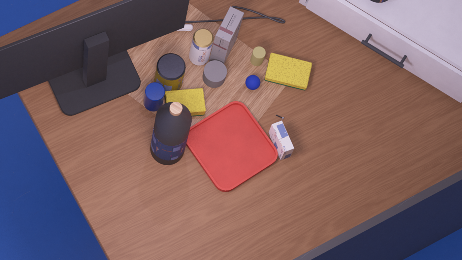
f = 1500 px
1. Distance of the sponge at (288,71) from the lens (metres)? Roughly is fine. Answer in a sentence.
The sponge at (288,71) is at a depth of 3.9 m.
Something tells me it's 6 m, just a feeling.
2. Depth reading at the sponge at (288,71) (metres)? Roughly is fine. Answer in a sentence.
The sponge at (288,71) is at a depth of 3.9 m.
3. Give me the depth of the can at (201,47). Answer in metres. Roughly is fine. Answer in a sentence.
The distance between the lens and the can at (201,47) is 3.8 m.
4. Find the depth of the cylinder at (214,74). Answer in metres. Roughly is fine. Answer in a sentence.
The distance between the lens and the cylinder at (214,74) is 3.9 m.
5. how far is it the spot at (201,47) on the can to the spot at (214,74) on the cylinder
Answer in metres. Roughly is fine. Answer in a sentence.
A straight line from the spot at (201,47) on the can to the spot at (214,74) on the cylinder would be 0.1 m long.
